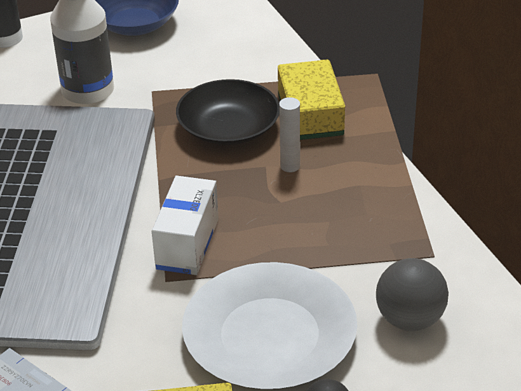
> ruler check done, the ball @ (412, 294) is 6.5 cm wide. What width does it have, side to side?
6.5 cm.
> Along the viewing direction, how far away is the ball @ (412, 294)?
111.1 cm.
